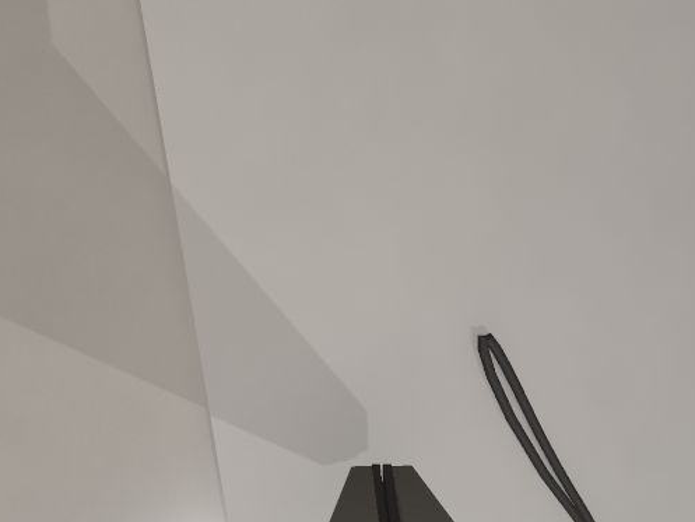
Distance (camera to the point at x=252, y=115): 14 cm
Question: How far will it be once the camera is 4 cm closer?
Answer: 10 cm.

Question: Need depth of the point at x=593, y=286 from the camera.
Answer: 17.2 cm.

